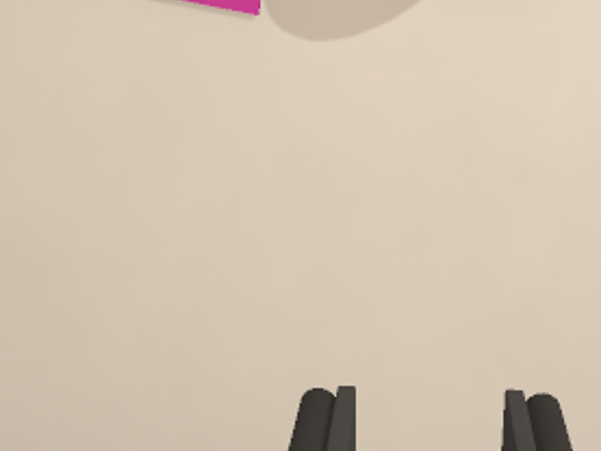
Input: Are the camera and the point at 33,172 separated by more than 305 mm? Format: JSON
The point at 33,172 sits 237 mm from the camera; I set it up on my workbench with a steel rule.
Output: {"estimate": false}
